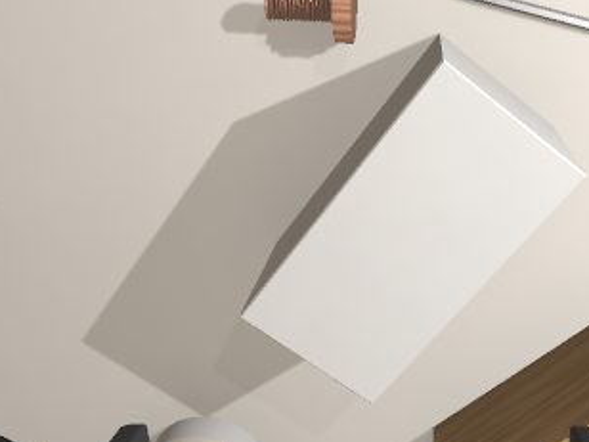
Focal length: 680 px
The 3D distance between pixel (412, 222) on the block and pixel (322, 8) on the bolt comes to 8.6 centimeters.
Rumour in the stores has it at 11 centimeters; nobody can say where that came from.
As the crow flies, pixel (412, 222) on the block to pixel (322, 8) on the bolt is 8.6 centimeters.
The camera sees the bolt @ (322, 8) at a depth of 24.5 centimeters.
